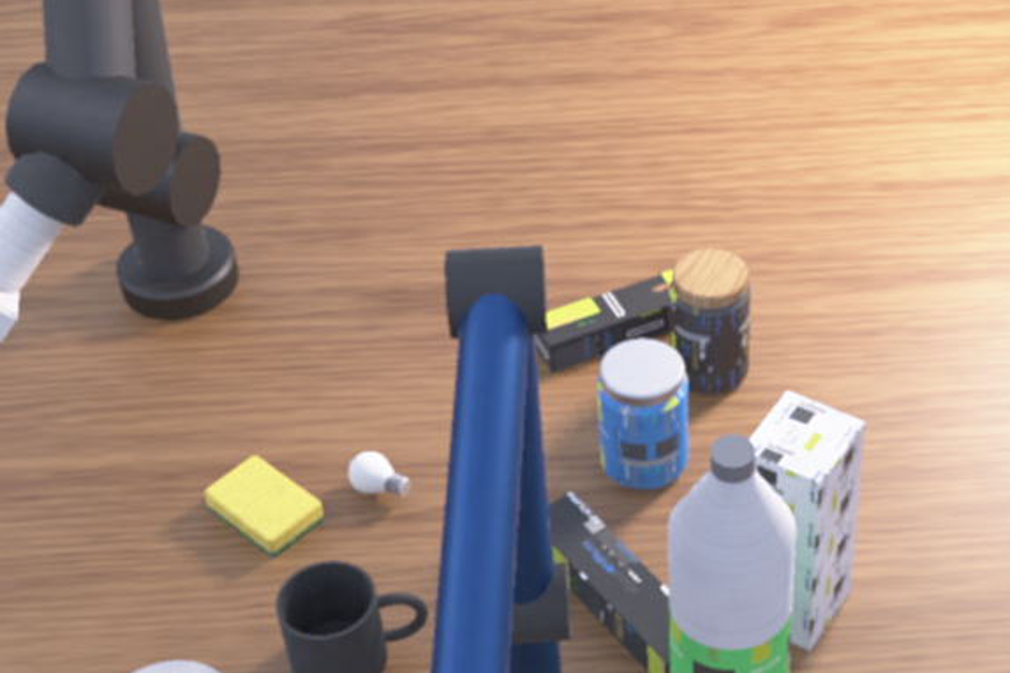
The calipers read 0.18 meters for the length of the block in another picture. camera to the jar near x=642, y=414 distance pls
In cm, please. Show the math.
Physical span ≈ 13.0 cm
Edges: (642, 340), (642, 488)
Span in the image = 488 − 340 = 148 px
Focal length ≈ 1820 px
Distance = focal length × physical span ÷ span in the image = 1820 × 13.0 ÷ 148 = 159.9 cm
